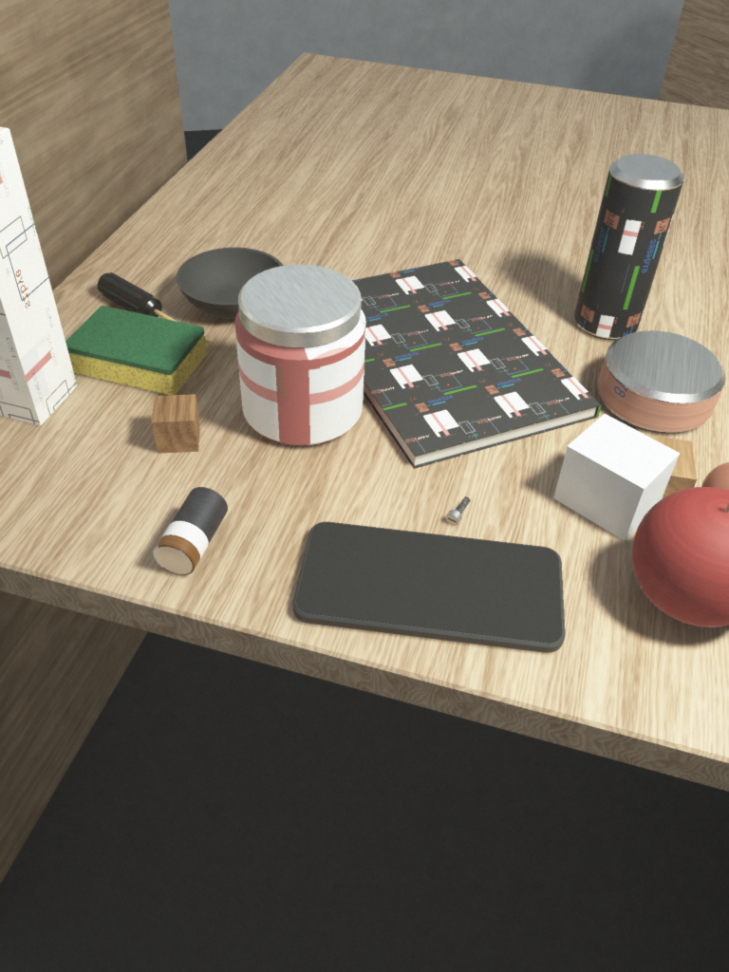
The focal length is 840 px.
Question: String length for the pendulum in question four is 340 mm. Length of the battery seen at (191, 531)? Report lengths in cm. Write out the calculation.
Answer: Depth ≈ 50.4 cm
Endpoints: (168, 569), (215, 490)
Apparent span = √((215 - 168)² + (569 - 490)²) = 92 px
Real span = depth × apparent span / focal length = 50.4 × 92 / 840 = 5.5 cm
